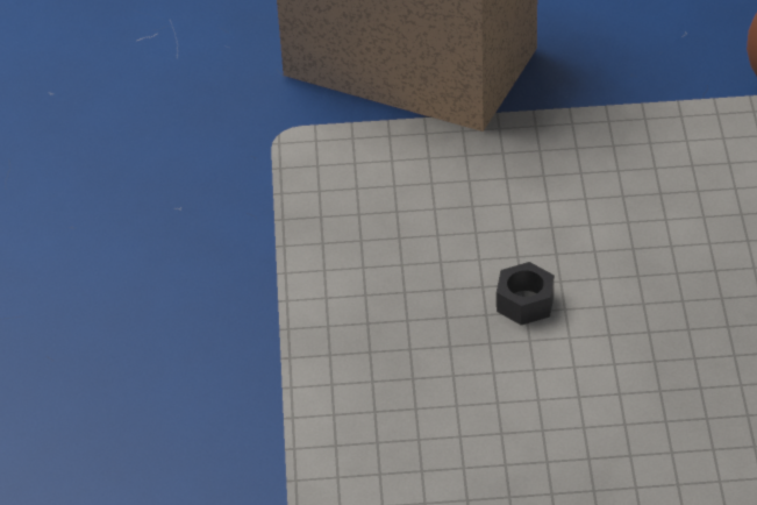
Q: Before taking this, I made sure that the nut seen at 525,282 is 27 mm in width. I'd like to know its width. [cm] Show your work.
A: Real size = 2.7 cm (given)
Answer: 2.7 cm
